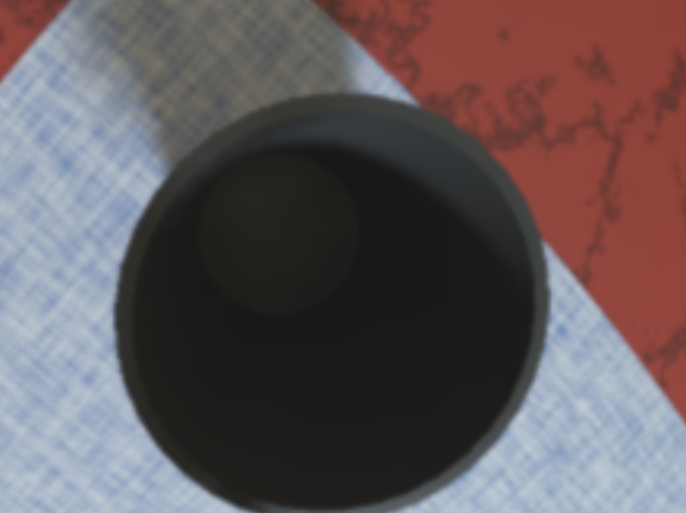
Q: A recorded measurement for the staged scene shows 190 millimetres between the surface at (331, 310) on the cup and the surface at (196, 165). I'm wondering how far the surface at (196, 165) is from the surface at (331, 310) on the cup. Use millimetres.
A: 190 millimetres
